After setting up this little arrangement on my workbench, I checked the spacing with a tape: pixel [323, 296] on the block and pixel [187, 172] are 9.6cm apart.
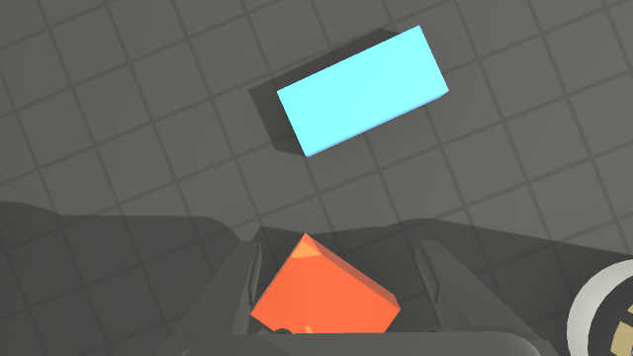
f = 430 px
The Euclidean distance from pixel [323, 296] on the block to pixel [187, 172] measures 9.6cm.
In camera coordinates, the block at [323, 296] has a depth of 20cm.
